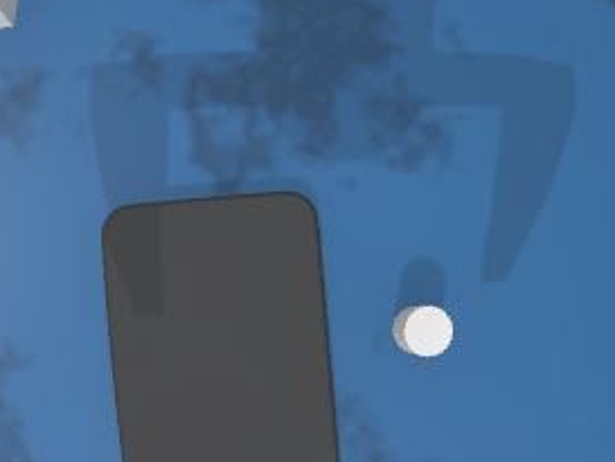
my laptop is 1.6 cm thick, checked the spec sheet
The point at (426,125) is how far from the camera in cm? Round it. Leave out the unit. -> 26
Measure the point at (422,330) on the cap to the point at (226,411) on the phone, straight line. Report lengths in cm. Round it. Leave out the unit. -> 7
